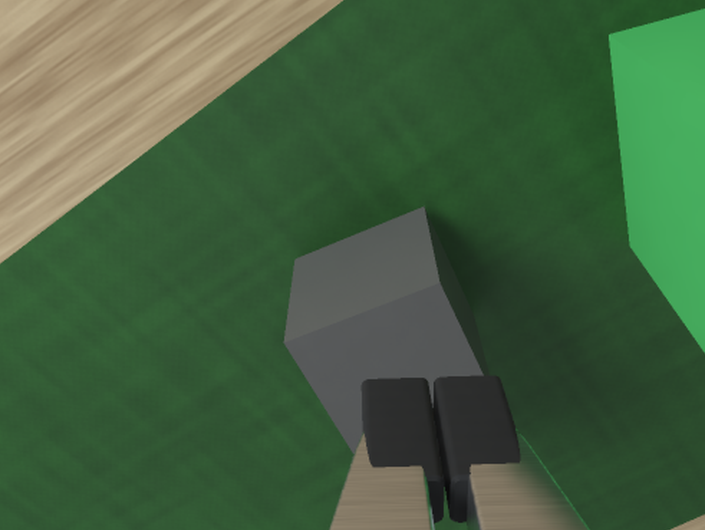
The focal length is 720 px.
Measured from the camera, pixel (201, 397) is 9 inches away.
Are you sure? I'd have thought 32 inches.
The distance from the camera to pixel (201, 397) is 9 inches.
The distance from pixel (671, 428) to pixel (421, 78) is 6 inches.
